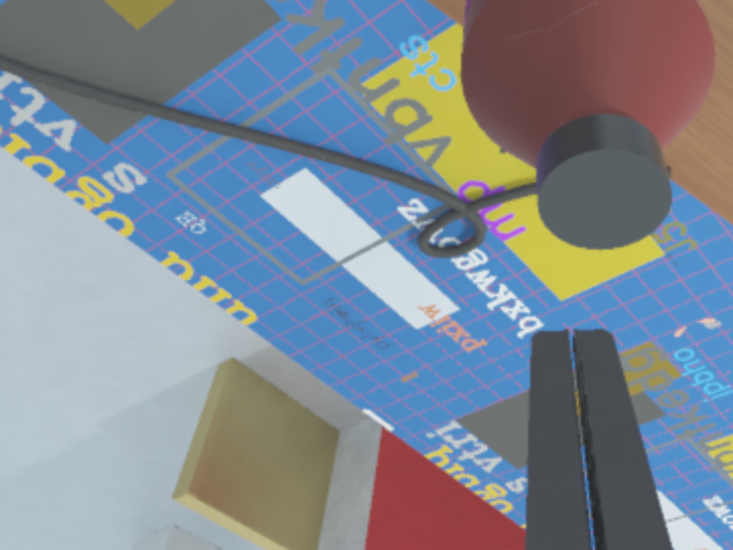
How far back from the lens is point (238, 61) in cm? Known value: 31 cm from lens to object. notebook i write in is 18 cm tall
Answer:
31 centimetres
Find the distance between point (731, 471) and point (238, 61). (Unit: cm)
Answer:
38.3 centimetres
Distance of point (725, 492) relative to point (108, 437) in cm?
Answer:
172.5 centimetres
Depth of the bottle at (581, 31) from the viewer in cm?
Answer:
15.1 centimetres
